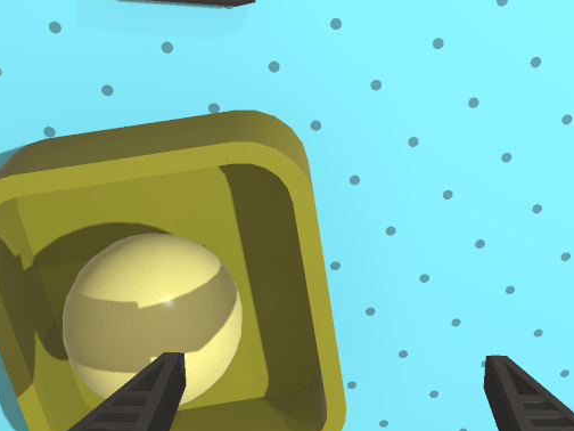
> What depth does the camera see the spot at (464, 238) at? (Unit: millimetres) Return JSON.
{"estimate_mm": 265}
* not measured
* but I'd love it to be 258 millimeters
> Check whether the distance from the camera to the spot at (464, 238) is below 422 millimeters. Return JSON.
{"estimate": true}
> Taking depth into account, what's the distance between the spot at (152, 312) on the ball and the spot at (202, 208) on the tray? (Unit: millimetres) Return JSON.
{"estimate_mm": 54}
